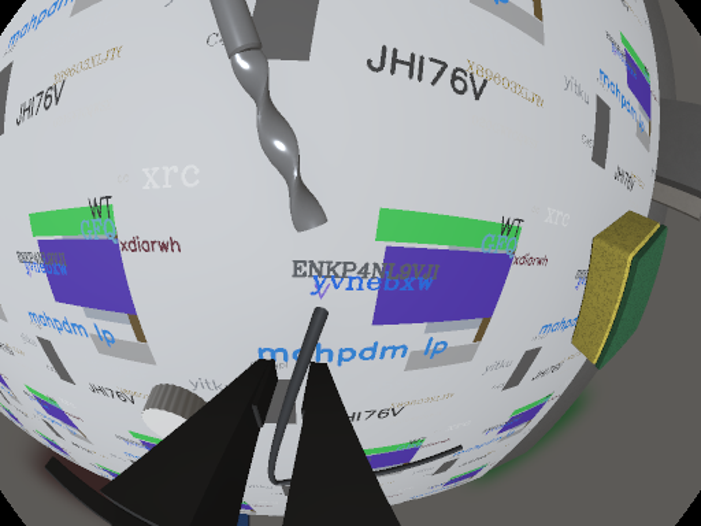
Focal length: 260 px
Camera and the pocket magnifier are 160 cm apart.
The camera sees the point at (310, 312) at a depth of 9 cm.
